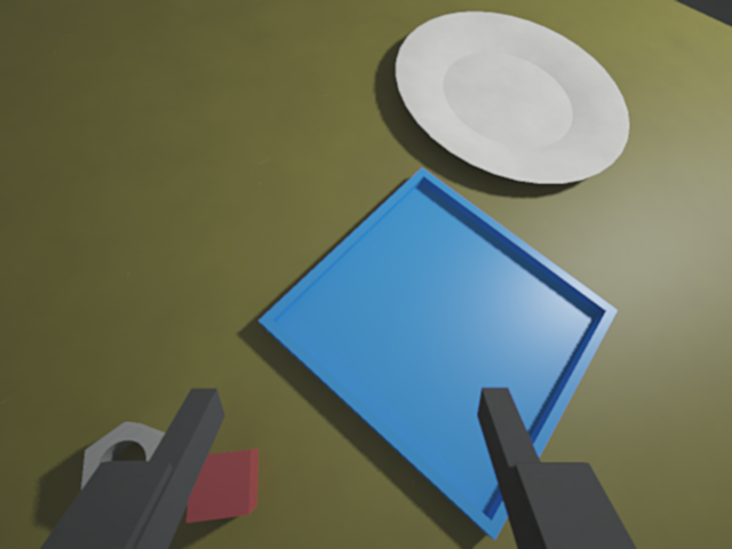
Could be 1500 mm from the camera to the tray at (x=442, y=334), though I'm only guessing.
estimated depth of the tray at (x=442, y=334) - 273 mm
